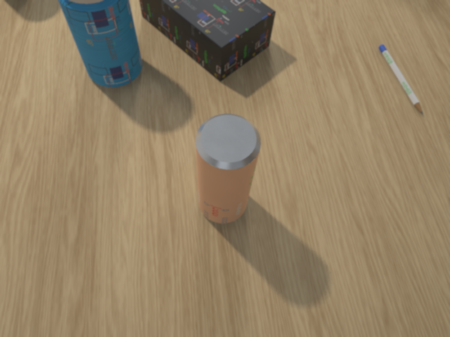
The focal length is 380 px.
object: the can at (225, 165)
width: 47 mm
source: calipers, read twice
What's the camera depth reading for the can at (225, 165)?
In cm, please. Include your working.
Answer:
Physical size = 4.7 cm, as given
Opposite edges: (197, 168), (255, 168)
Size in pixels = 255 - 197 = 58 px
Depth = focal length * physical size / size in pixels = 380 * 4.7 / 58 = 30.8 cm
